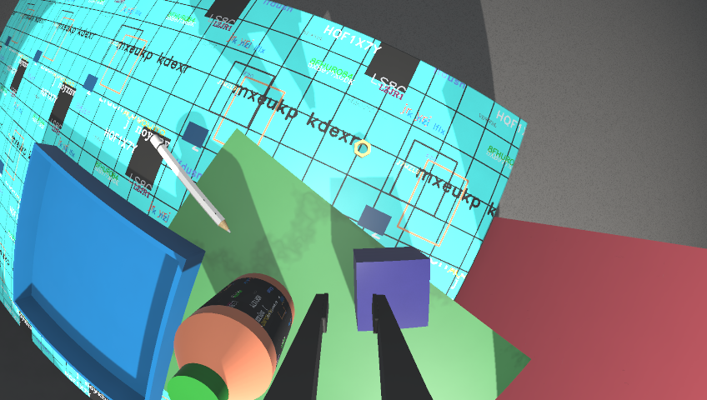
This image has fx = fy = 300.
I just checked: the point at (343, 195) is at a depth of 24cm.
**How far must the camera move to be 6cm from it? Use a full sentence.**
Going by the figure you gave, it's 18cm.

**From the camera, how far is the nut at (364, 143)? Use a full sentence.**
Seen from the camera, the nut at (364, 143) lies at a depth of 23.4cm.

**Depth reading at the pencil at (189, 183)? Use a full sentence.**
Along the camera's viewing axis, the pencil at (189, 183) is 22.6cm out.

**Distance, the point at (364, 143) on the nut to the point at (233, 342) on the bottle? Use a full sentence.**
The direct distance between the point at (364, 143) on the nut and the point at (233, 342) on the bottle works out to 16.9cm.

